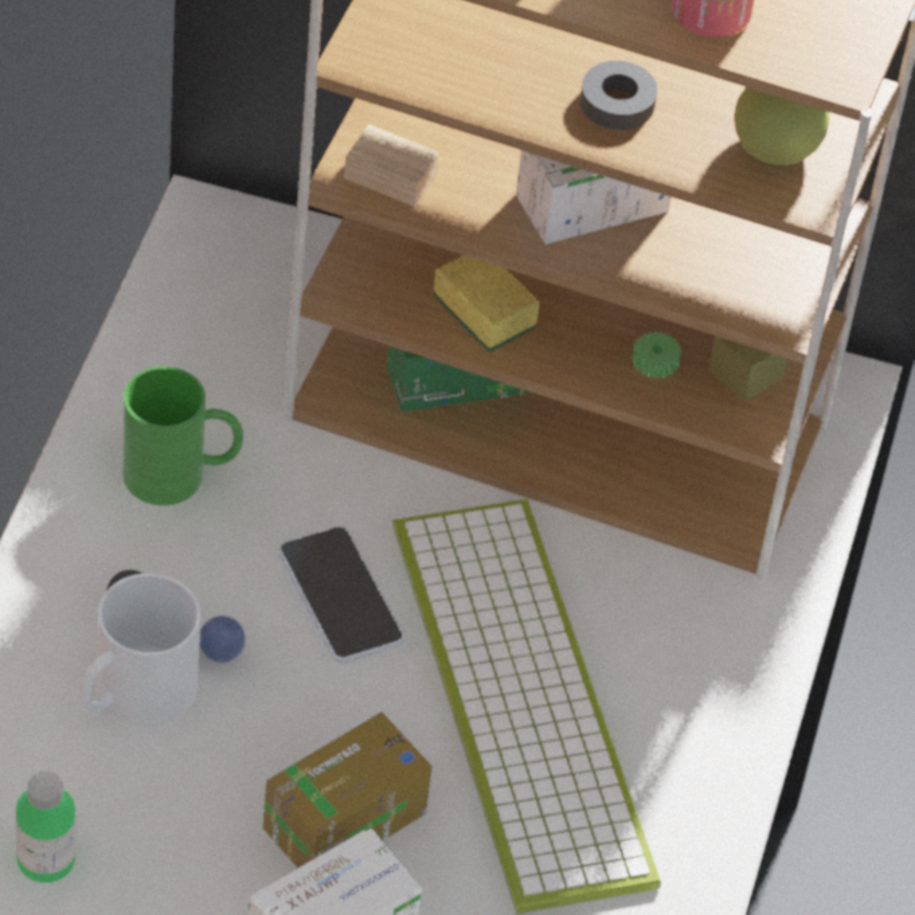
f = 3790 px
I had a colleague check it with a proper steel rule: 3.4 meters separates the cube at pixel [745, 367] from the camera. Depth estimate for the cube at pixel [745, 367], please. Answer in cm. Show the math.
Distance: about 340.0 cm (as stated)
No estimate is needed, so the answer is 340.0 cm.
